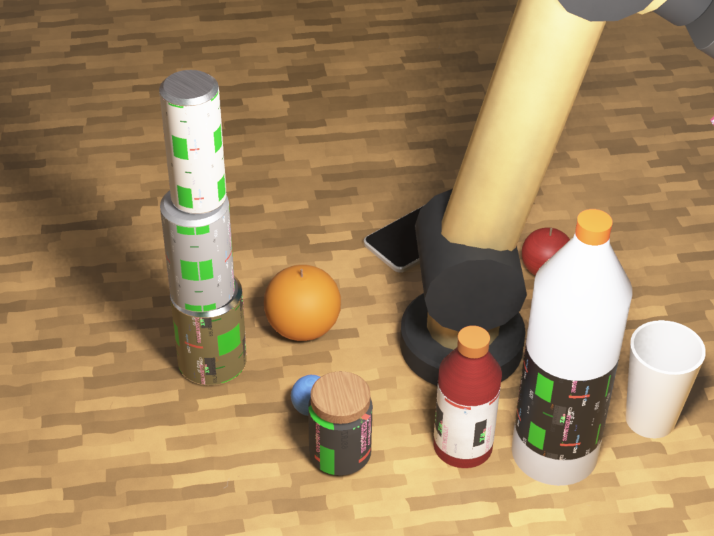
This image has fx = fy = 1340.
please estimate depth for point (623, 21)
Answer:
about 196 cm
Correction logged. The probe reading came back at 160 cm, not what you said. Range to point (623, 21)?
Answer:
160 cm
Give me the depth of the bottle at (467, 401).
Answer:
about 105 cm
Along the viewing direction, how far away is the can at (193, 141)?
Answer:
about 99 cm
